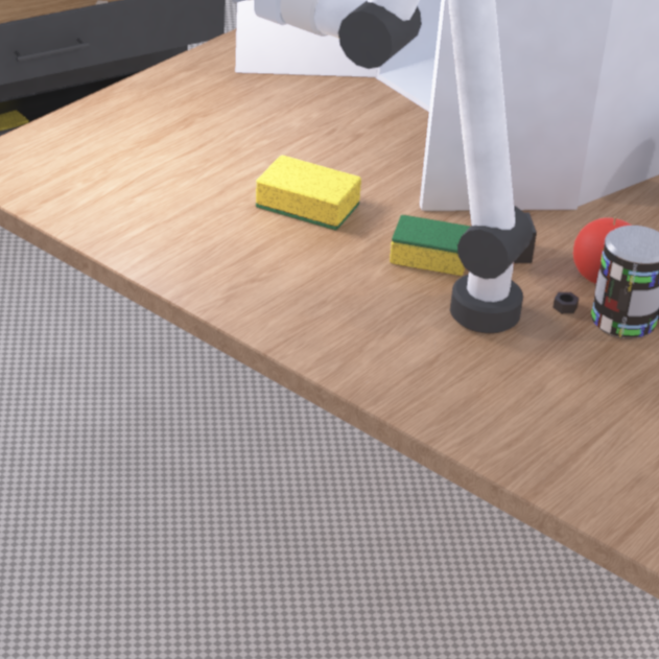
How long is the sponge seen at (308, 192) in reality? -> 0.12 m.
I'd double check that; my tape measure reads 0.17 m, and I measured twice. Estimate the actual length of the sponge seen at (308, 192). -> Using the given value, 0.17 m.
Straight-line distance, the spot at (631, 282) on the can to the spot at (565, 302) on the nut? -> It comes to 0.14 m.
